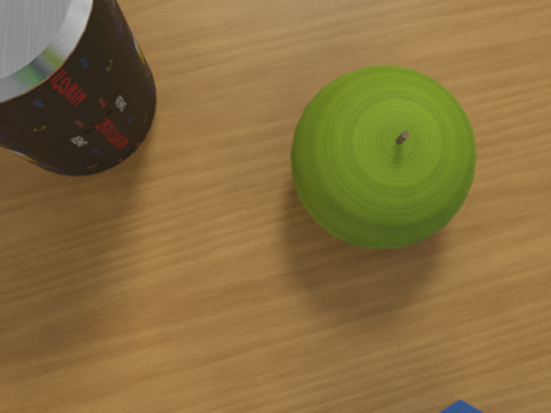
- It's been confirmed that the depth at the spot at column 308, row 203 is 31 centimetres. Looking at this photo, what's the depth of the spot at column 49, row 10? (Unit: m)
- 0.212 meters from the camera.
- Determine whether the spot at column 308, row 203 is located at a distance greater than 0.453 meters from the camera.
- No
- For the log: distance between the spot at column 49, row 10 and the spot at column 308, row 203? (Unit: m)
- 0.143 meters
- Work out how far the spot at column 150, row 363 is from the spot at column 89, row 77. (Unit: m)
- 0.164 meters
